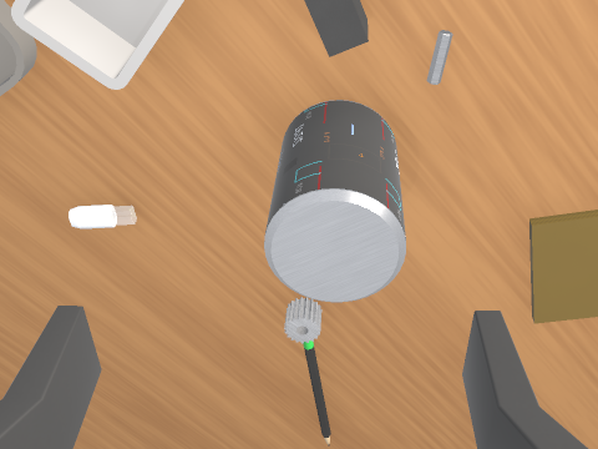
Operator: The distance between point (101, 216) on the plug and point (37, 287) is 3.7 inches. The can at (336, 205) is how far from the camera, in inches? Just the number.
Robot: 11.5
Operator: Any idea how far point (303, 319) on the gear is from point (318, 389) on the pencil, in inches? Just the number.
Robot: 3.4
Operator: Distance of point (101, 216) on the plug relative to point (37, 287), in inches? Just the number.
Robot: 3.7
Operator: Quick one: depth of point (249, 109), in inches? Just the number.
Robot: 14.8
